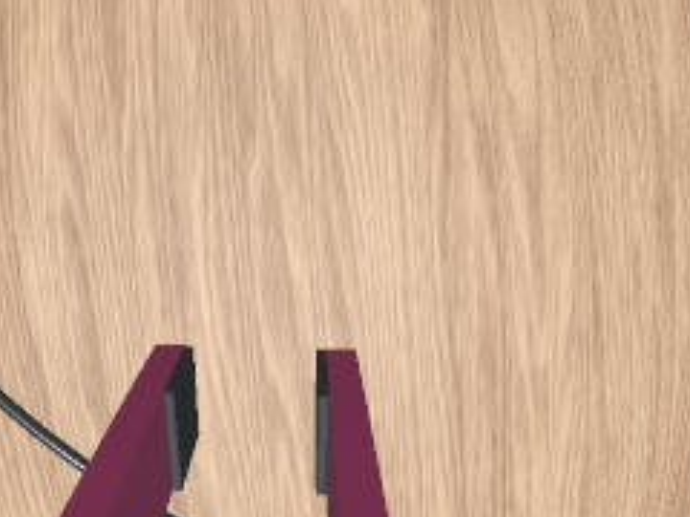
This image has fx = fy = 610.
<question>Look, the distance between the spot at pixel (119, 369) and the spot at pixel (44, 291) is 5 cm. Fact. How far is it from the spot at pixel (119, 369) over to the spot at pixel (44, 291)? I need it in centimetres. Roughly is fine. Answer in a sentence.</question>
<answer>In the real scene, the spot at pixel (119, 369) and the spot at pixel (44, 291) are separated by 5 cm, point to point.</answer>
